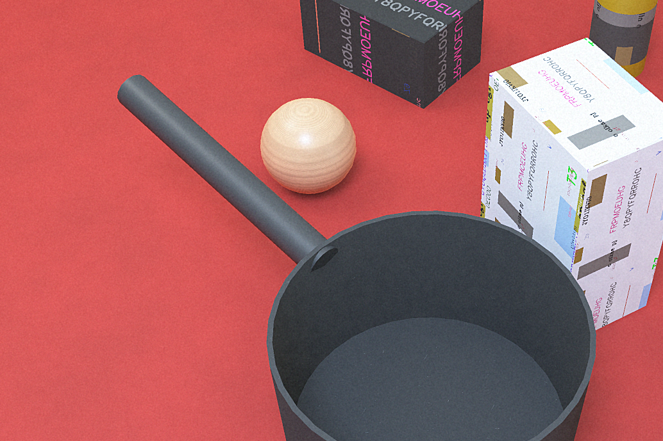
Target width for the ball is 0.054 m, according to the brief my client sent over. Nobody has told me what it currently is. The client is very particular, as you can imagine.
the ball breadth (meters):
0.065
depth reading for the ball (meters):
0.692
